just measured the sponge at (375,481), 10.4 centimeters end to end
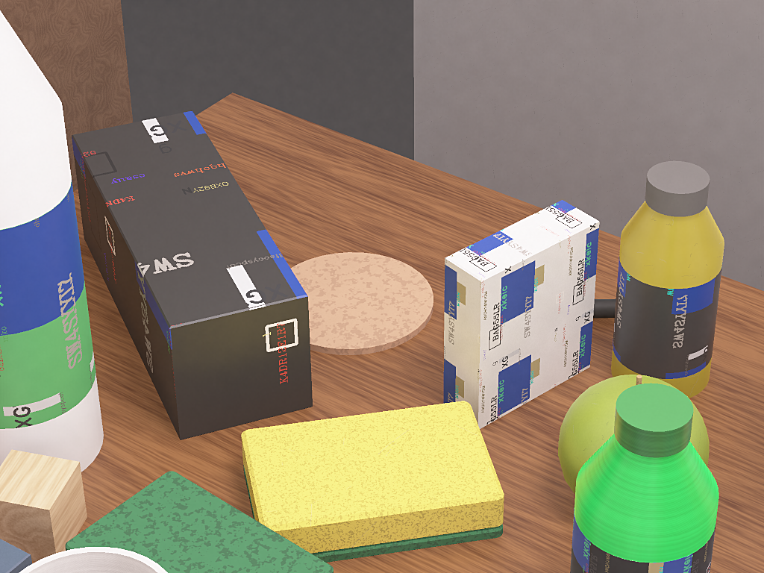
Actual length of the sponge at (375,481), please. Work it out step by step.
Actual span: about 10.4 cm, as given
No estimate is needed, so the answer is 10.4 cm.
